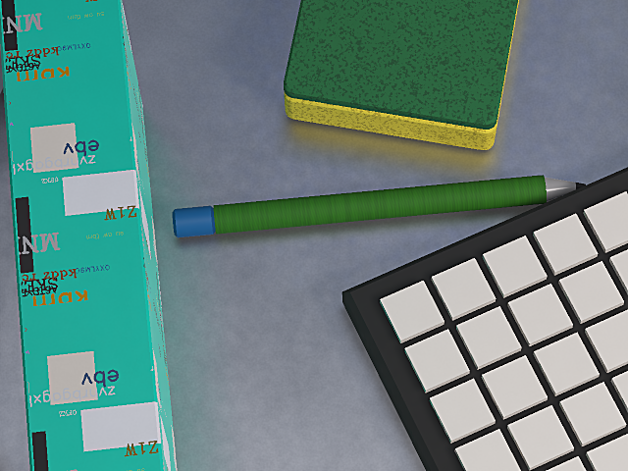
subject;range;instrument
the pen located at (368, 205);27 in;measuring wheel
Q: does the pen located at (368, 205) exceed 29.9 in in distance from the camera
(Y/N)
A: N
